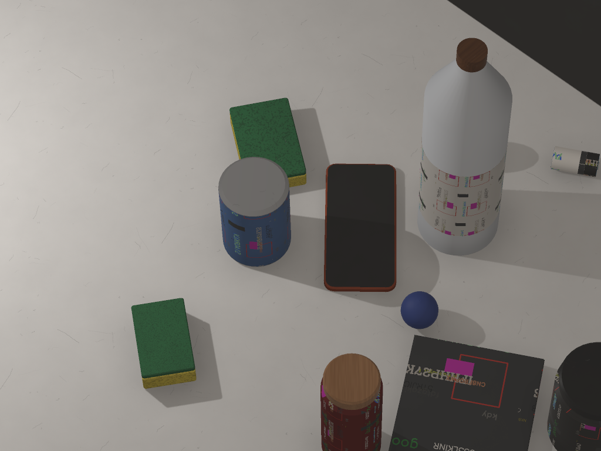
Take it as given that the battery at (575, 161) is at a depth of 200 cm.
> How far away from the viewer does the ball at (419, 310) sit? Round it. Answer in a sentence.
The camera is 191 cm from the ball at (419, 310).
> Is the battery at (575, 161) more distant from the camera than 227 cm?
no
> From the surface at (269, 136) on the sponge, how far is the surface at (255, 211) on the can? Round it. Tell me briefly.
14 cm
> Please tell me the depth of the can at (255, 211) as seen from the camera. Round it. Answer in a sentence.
That's 189 cm.
